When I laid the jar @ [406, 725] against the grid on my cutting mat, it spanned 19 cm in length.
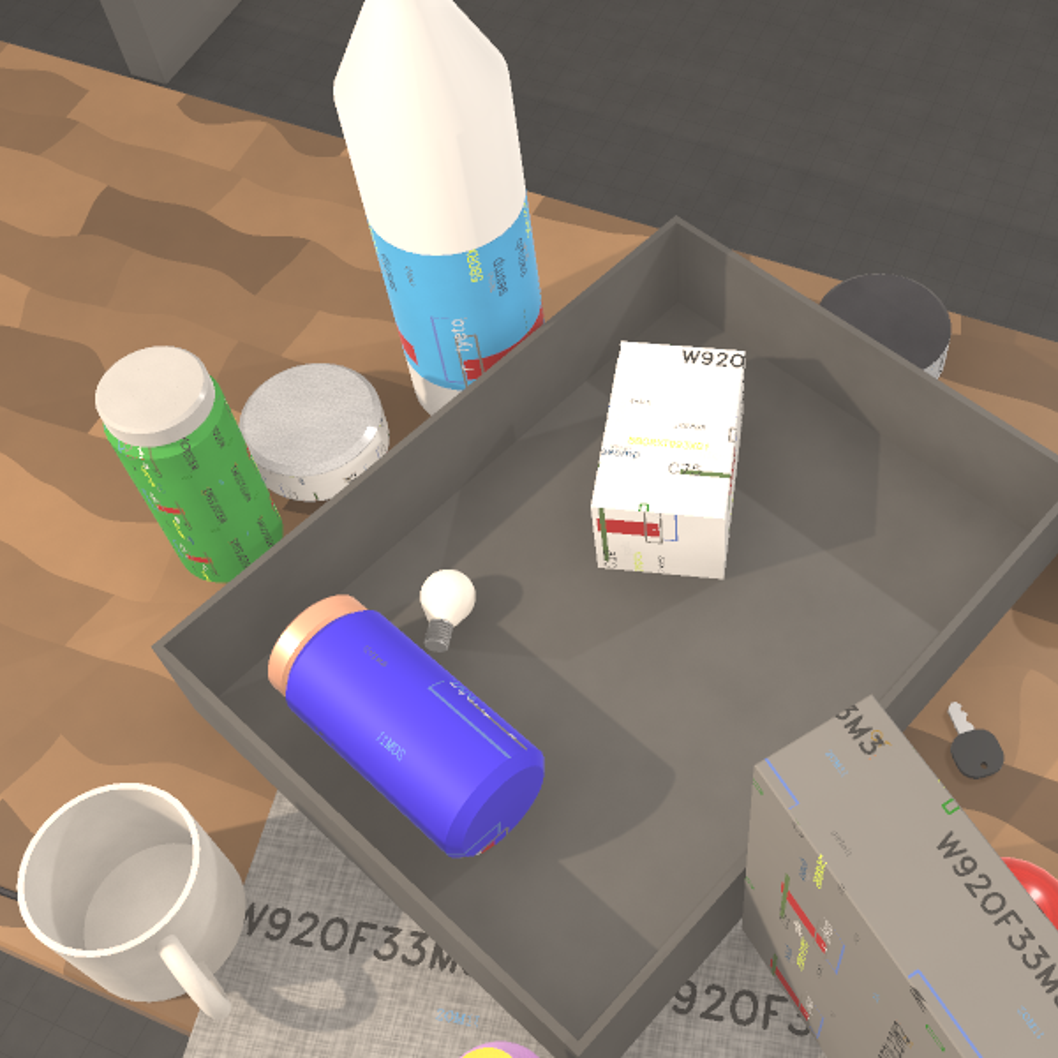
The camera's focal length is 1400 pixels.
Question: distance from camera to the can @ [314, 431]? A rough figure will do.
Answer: About 102 cm

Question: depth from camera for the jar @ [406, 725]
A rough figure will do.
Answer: About 84 cm

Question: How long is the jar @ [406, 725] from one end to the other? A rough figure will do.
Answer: 19 cm

